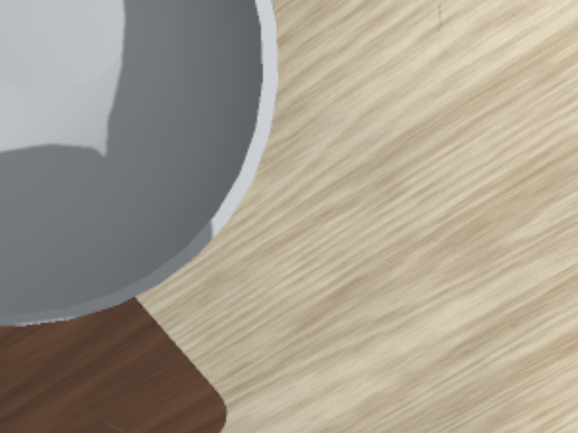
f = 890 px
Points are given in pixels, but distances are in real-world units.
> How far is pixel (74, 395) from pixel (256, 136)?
About 0.135 metres
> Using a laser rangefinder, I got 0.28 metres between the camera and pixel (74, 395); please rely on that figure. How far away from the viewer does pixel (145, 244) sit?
About 0.209 metres
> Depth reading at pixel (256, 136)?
About 0.18 metres
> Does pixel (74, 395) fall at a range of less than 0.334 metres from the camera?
Yes
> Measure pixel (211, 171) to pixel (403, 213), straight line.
About 0.061 metres
